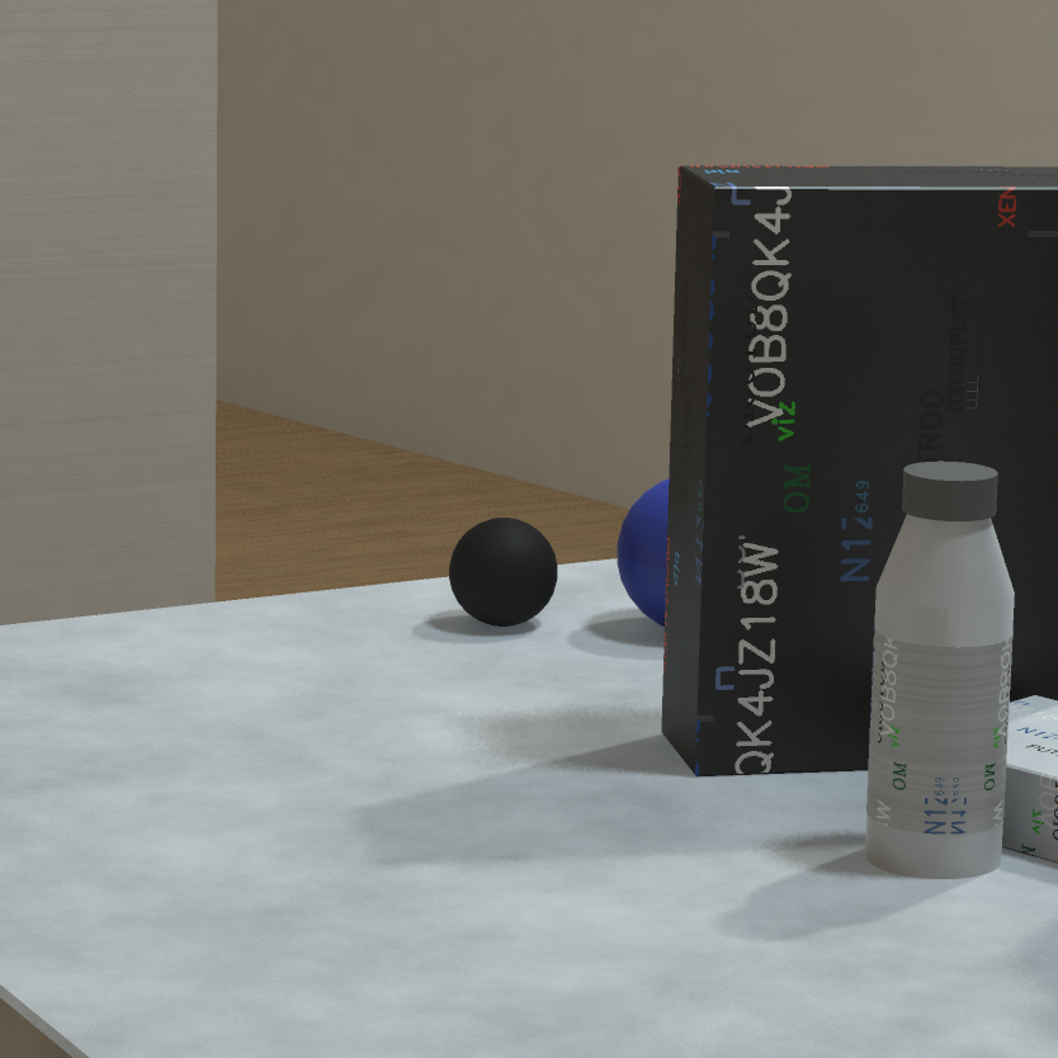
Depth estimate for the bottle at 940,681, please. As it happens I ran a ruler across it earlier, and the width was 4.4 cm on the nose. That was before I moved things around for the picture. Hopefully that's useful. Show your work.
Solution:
Real span = 4.4 cm (as stated)
Endpoints: (873, 667), (1010, 673)
Span in the image = √((1010 − 873)² + (673 − 667)²) = 137 px
Focal length ≈ 3790 px
Depth = focal length × real span ÷ span in the image = 3790 × 4.4 ÷ 137 = 121.7 cm
